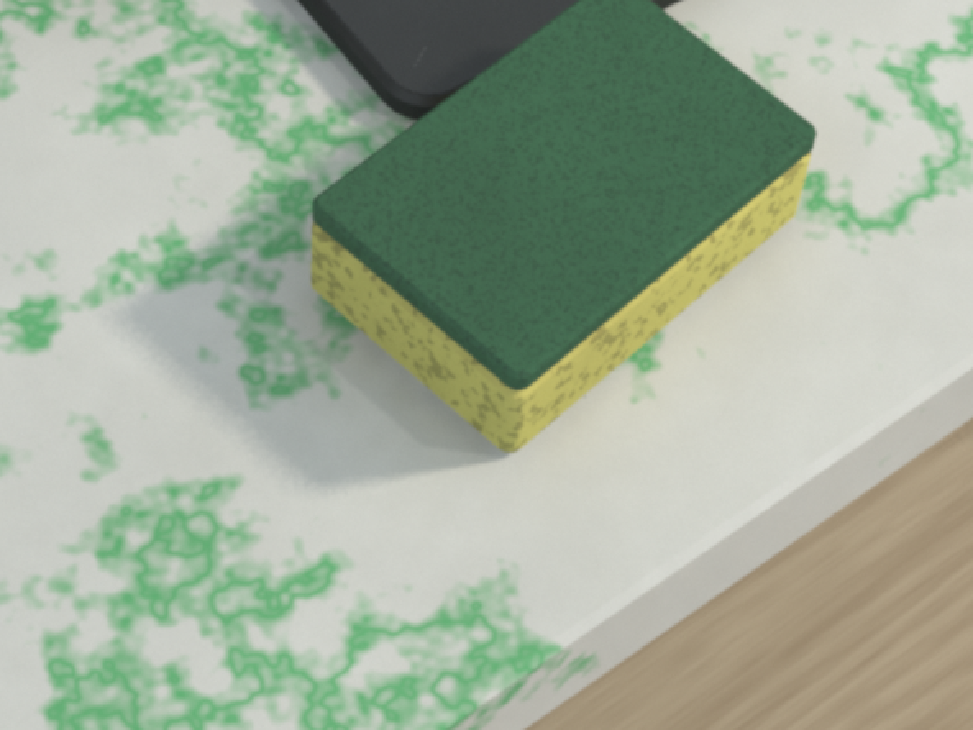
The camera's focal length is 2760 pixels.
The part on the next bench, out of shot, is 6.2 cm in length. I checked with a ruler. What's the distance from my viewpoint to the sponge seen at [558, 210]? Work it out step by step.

Real size ≈ 9.3 cm
Opposite edges: (385, 350), (728, 60)
Size in the image = √((728 − 385)² + (350 − 60)²) = 449 px
Distance from the camera = focal length × real size ÷ size in the image = 2760 × 9.3 ÷ 449 = 57.2 cm
